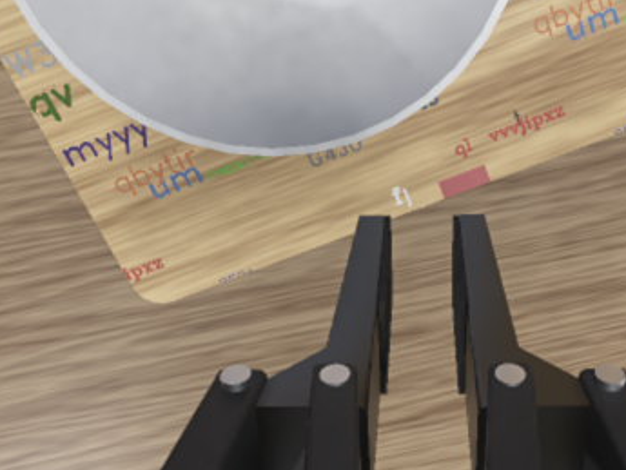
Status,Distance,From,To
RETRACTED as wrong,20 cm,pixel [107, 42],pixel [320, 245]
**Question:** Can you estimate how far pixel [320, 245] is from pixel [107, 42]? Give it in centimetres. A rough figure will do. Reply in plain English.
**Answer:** Straight line: 12 cm.

